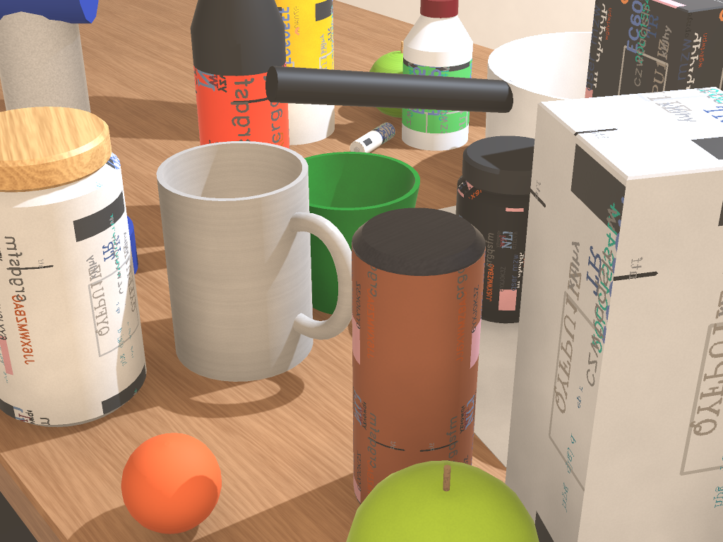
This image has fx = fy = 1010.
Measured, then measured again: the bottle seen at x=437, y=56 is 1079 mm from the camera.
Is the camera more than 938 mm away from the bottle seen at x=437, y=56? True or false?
true
